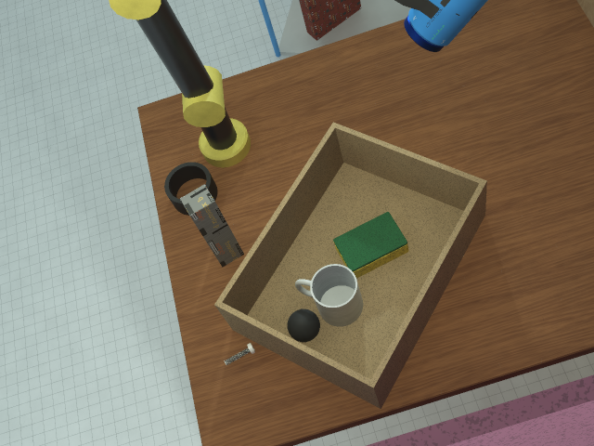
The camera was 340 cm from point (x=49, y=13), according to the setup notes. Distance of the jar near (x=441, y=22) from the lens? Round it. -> 145 cm.
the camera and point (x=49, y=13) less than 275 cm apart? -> Nope.
